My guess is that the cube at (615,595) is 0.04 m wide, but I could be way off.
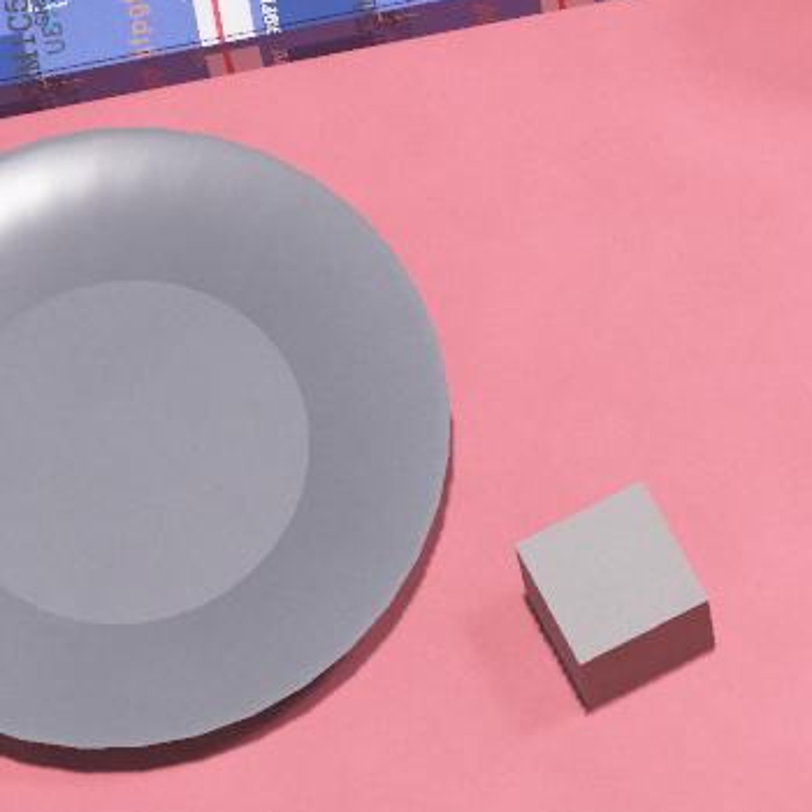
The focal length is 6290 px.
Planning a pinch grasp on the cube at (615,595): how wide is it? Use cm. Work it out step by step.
Depth: about 131.7 cm
Endpoints: (548, 629), (686, 559)
Size in the image = sqrt((686 - 548)^2 + (629 - 559)^2) = 155 px
Actual size = depth * size in the image / focal length = 131.7 * 155 / 6290 = 3.2 cm
